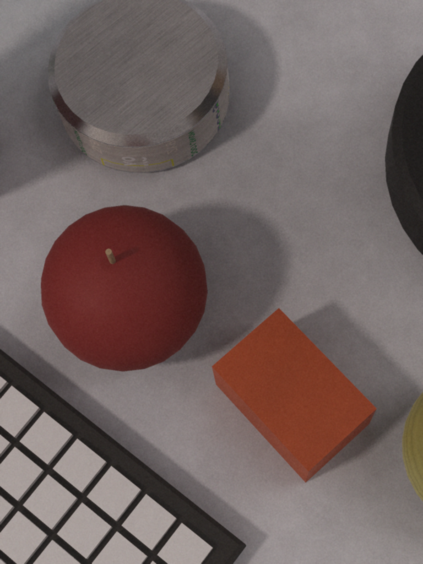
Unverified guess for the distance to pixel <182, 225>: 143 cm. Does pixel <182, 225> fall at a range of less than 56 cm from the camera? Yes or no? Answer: yes
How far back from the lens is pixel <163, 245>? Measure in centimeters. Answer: 39 cm
